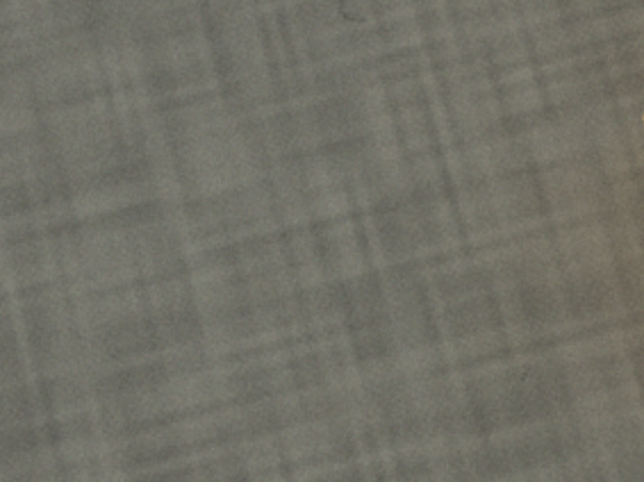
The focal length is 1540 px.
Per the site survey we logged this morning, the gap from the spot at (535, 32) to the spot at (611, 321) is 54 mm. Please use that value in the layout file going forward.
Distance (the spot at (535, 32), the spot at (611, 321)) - 54 mm
